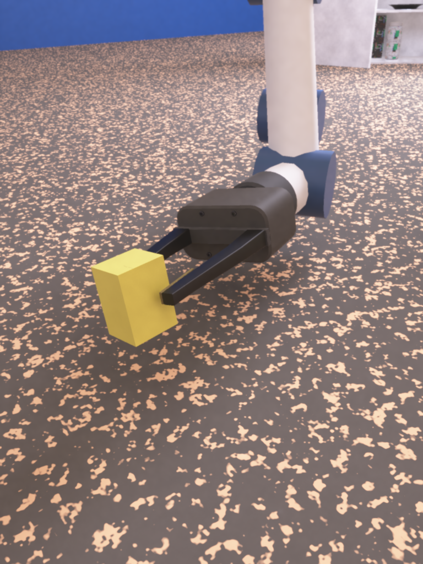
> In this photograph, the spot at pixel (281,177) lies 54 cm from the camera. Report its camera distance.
54 cm
